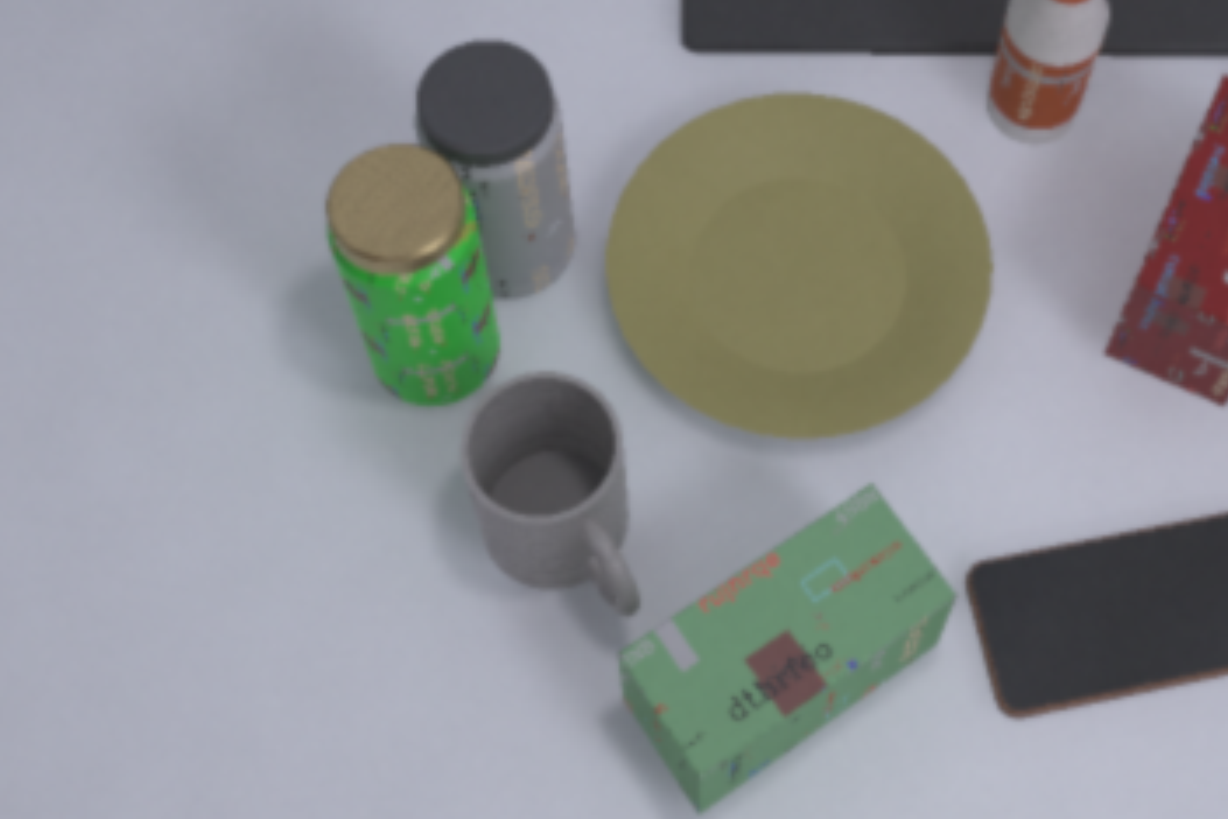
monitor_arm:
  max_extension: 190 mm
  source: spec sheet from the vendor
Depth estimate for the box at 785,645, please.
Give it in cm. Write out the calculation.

True span ≈ 13.4 cm
Edges: (652, 738), (917, 549)
Span in pixels = √((917 - 652)² + (738 - 549)²) = 325 px
Focal length ≈ 1900 px
Distance from the camera = focal length × true span / span in pixels = 1900 × 13.4 / 325 = 78.3 cm
